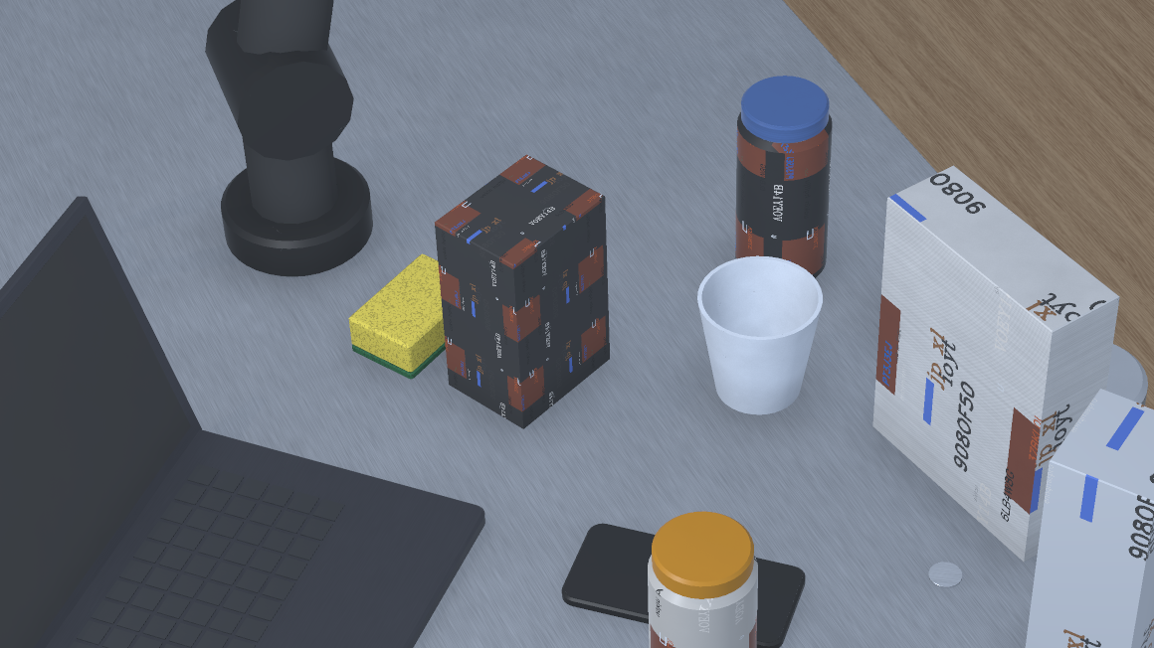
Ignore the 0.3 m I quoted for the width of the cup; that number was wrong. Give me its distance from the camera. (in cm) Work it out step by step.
True size ≈ 7.7 cm
Edge pixels: (707, 345), (816, 323)
Apparent size = √((816 - 707)² + (345 - 323)²) = 111 px
Focal length ≈ 2740 px
Distance from the camera = focal length × true size / apparent size = 2740 × 7.7 / 111 = 190.1 cm
